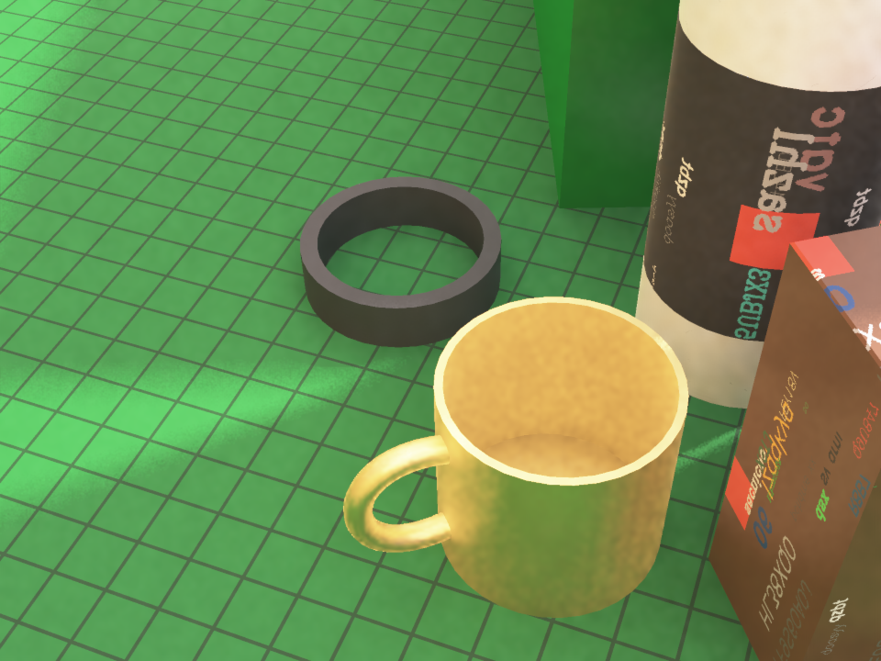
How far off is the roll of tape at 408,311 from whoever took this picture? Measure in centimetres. 49.4 cm
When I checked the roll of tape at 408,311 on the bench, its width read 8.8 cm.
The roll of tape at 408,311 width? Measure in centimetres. 8.8 cm
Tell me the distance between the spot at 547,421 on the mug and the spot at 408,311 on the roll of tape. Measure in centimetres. 7.8 cm
